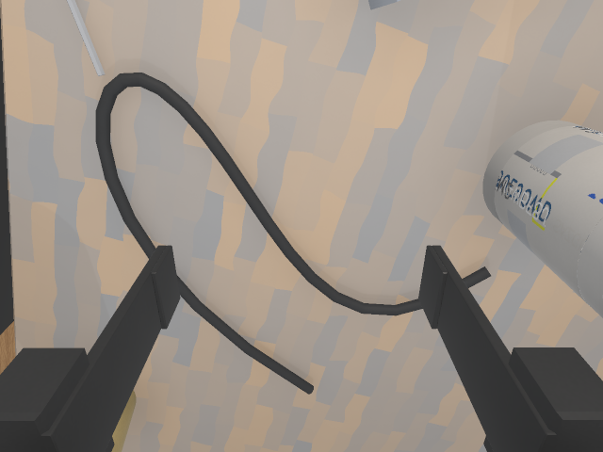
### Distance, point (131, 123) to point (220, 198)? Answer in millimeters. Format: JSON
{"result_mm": 59}

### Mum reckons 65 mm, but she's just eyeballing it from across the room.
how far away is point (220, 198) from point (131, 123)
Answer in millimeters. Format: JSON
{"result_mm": 59}

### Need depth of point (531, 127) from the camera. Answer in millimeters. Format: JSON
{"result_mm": 206}

